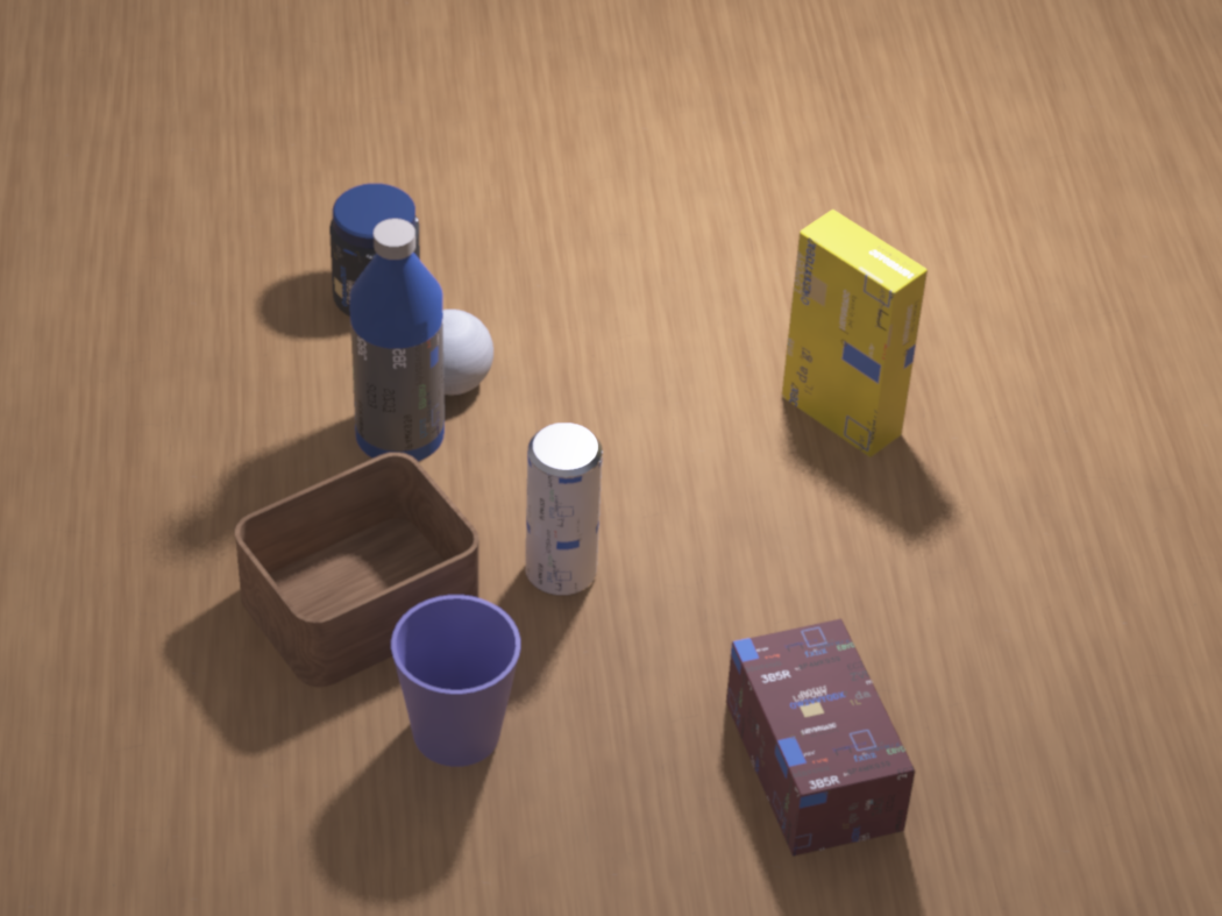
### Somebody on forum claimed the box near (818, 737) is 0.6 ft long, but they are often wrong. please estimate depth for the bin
6.8 ft

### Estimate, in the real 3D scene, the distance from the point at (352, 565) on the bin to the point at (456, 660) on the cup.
0.5 ft

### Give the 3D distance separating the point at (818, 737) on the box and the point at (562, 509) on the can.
0.8 ft

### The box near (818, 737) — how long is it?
0.5 ft

